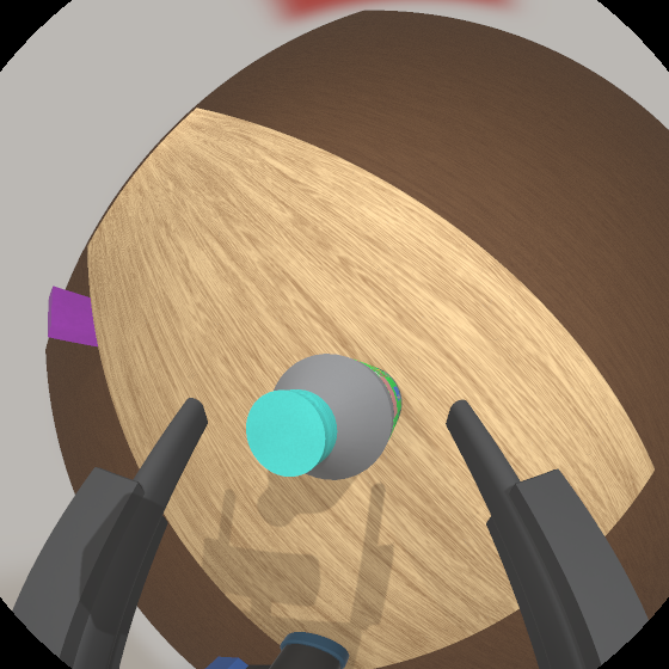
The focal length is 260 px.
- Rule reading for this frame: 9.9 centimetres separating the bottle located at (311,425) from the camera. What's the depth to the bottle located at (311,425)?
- 9.9 centimetres
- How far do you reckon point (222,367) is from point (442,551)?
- 35.6 centimetres
